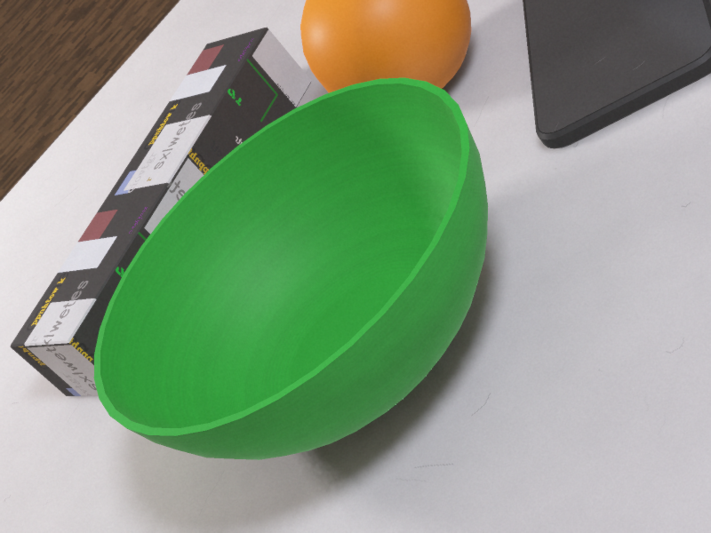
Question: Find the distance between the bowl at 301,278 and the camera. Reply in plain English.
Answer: Roughly 58 centimetres from the viewpoint.

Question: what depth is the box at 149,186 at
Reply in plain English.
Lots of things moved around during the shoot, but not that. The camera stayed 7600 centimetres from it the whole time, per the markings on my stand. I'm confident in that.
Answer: That 7600 centimetres doesn't fit this picture. I'd estimate 66 centimetres.

